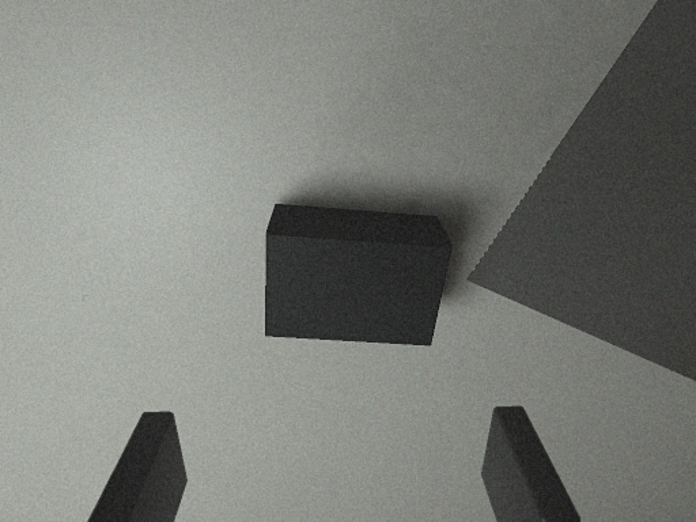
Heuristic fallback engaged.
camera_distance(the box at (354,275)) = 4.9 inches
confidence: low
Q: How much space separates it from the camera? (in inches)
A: 6.6 inches.
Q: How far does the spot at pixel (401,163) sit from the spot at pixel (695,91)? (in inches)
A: 4.3 inches.
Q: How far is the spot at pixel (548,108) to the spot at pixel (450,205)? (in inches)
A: 2 inches.
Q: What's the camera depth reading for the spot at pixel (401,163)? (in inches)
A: 7 inches.
